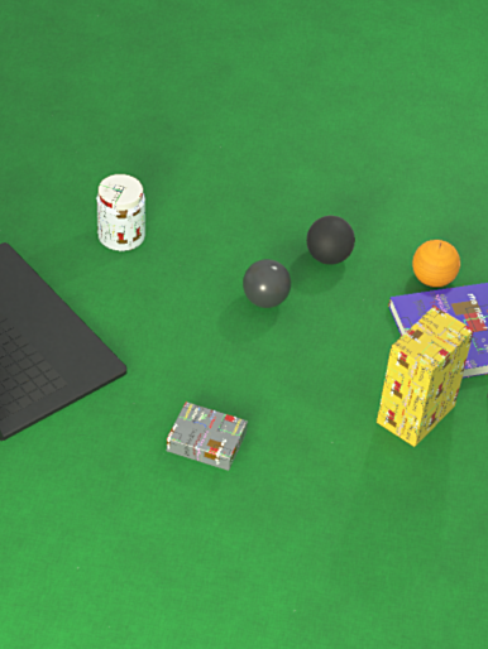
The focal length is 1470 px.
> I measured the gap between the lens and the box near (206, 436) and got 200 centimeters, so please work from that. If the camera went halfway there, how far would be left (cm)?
100 centimeters.
